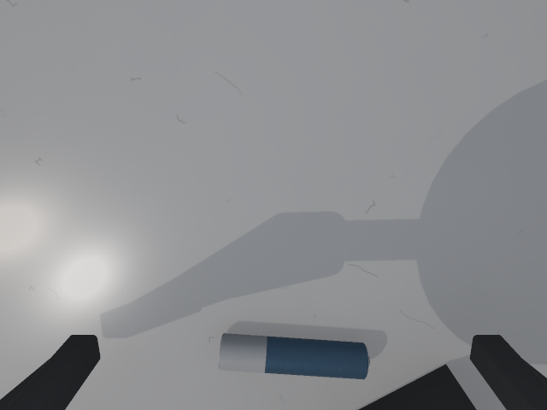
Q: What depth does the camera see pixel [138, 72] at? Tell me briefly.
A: 9.8 cm, roughly.
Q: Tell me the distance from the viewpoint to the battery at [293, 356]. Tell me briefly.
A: Estimated at 10.9 cm.
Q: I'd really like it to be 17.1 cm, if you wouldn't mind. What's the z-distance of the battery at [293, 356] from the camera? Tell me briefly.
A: Its depth is about 10.9 cm.
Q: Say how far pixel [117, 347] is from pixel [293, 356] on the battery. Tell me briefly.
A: About 5.7 cm apart.
